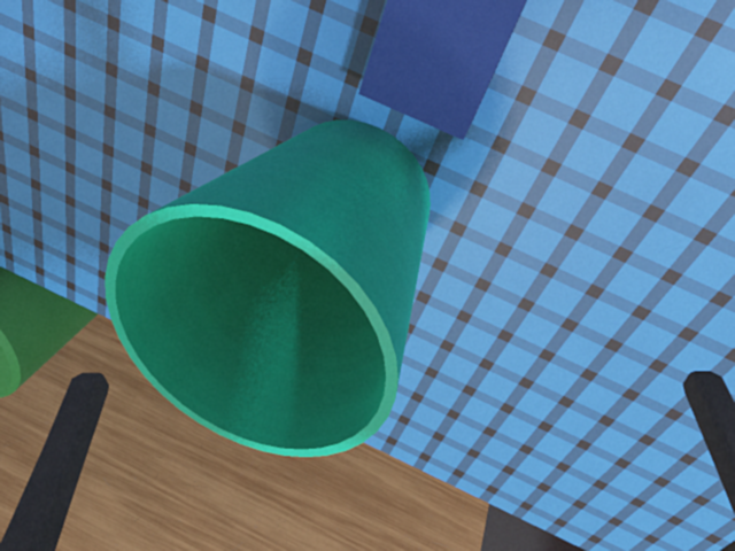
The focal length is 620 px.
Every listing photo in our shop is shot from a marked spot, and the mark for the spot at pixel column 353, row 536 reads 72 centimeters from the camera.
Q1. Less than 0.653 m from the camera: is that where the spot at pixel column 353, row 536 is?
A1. no

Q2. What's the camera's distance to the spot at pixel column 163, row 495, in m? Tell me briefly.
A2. That's 0.688 m.

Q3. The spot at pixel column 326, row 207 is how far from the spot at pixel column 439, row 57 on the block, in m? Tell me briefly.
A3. Straight line: 0.069 m.

